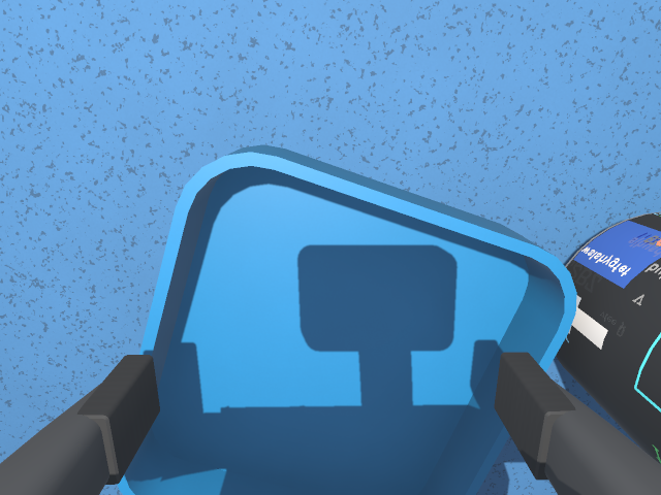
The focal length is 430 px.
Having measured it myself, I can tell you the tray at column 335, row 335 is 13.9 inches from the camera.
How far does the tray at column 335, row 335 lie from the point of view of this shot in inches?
According to the information above, 13.9 inches.

